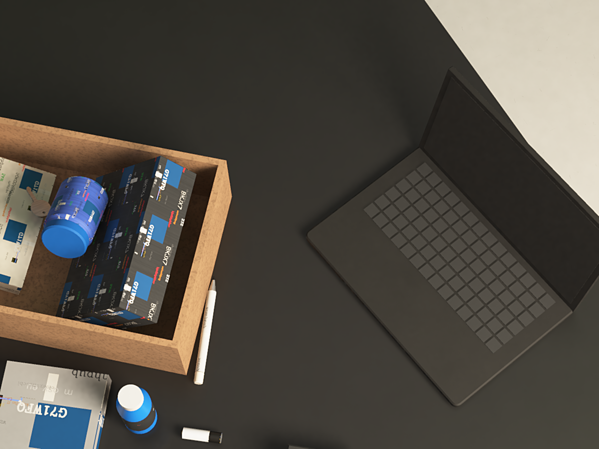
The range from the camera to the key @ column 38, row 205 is 6 ft.
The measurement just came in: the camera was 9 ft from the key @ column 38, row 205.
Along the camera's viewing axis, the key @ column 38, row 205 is 9 ft out.
